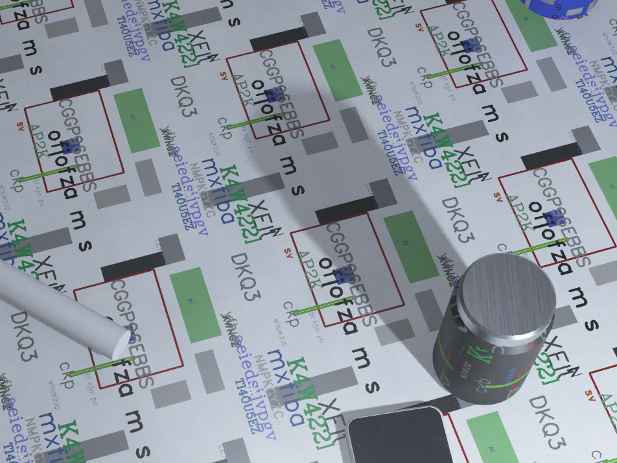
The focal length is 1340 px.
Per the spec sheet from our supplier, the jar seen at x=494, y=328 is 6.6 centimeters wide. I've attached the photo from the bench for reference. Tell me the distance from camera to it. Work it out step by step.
Real size = 6.6 cm, as given
Edge pixels: (448, 306), (539, 351)
Size in the image = √((539 - 448)² + (351 - 306)²) = 102 px
Depth = focal length × real size / size in the image = 1340 × 6.6 / 102 = 86.7 cm
